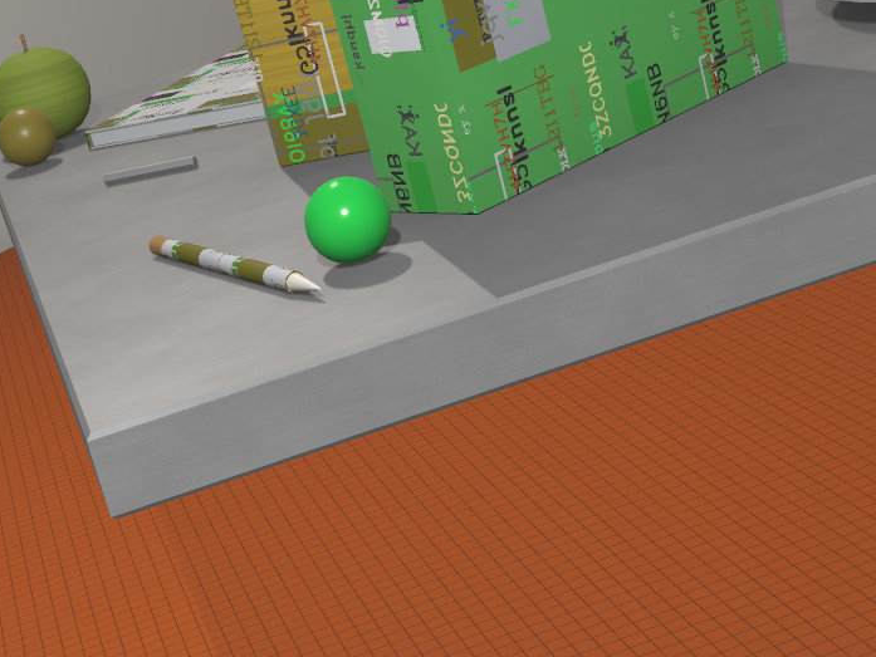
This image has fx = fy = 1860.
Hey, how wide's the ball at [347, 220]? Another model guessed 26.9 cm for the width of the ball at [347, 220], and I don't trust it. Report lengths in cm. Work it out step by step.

Depth ≈ 67.2 cm
Opposite edges: (304, 220), (391, 220)
Size in the image = 391 - 304 = 87 px
True size = depth · size in the image / focal length = 67.2 · 87 / 1860 = 3.1 cm
